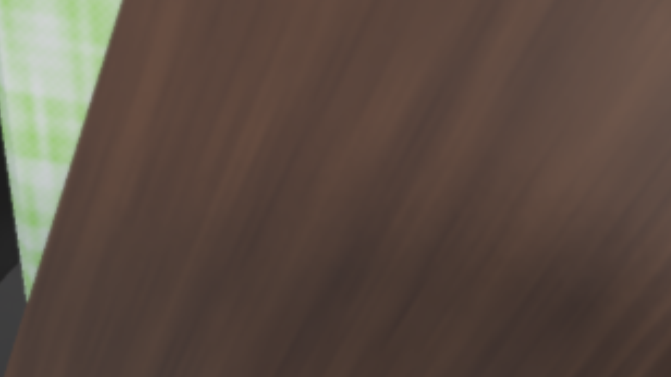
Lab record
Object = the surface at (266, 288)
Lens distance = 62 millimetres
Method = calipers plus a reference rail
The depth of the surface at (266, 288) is 62 millimetres.
